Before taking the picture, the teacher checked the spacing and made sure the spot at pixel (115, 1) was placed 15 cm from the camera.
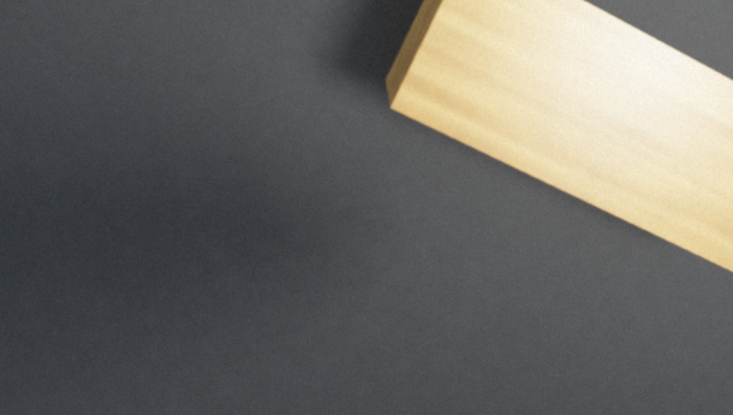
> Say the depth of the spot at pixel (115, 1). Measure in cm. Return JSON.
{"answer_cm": 15}
